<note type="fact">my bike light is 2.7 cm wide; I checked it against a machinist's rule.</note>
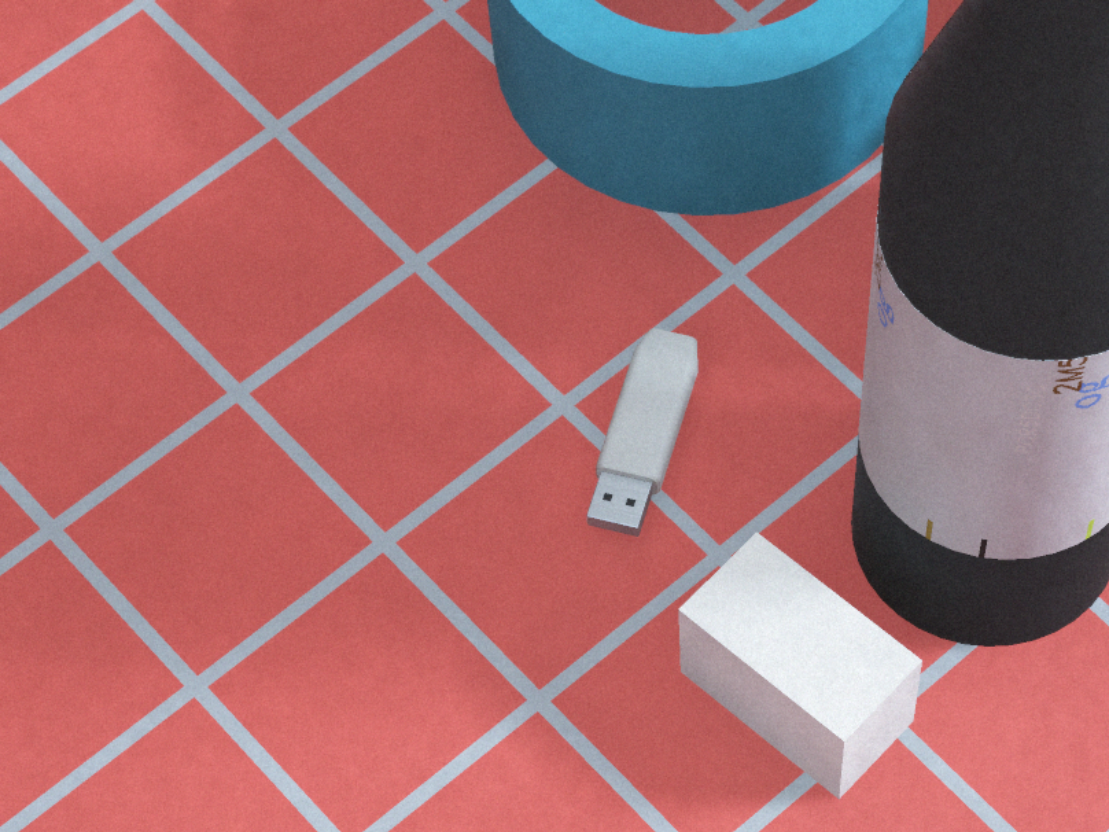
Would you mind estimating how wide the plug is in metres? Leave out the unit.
0.015
